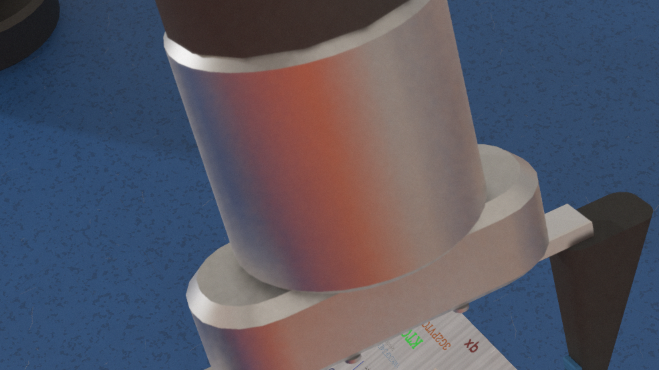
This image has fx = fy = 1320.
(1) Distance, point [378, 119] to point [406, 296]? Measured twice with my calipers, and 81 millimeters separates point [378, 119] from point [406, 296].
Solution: 81 millimeters
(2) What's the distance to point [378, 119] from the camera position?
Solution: About 401 millimeters
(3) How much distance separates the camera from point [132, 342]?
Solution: About 866 millimeters
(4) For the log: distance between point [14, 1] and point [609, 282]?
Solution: About 678 millimeters
